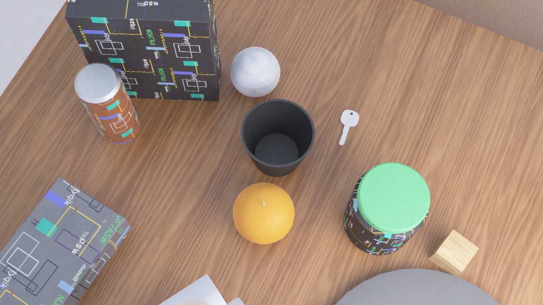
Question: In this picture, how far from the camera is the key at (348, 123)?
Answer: about 87.6cm

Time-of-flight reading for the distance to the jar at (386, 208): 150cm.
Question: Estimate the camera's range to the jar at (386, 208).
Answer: 150cm

